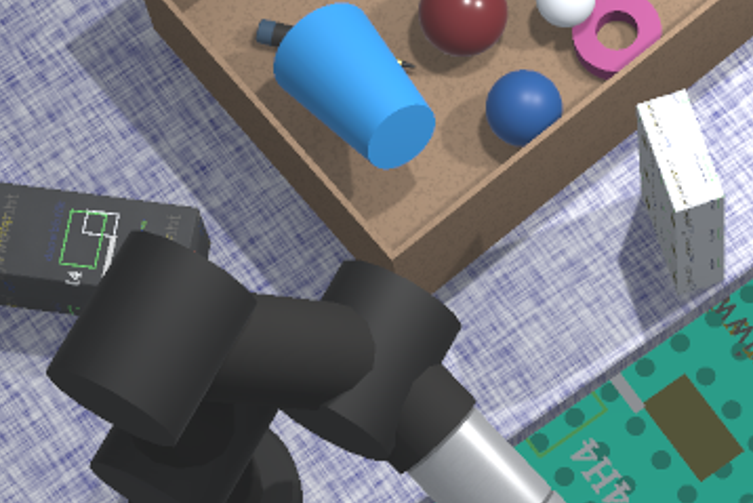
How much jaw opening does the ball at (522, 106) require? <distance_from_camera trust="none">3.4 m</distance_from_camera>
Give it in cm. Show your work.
Depth ≈ 268.7 cm
Opposite edges: (492, 127), (550, 81)
Span in pixels = √((550 − 492)² + (127 − 81)²) = 74 px
Focal length ≈ 3680 px
Physical span = depth × span in pixels / focal length = 268.7 × 74 / 3680 = 5.4 cm
